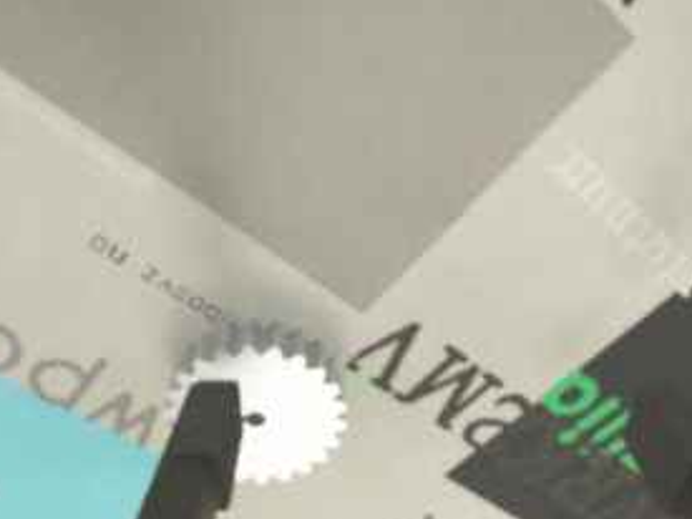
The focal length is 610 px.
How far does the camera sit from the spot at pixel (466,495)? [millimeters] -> 189 mm
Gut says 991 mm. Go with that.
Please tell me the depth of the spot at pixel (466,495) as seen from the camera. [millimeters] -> 189 mm
